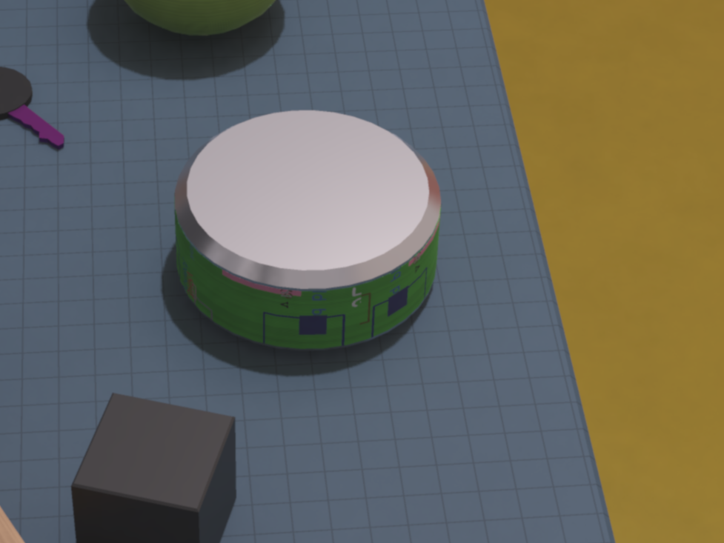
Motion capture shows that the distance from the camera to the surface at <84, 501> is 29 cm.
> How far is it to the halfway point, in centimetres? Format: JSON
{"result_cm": 14.5}
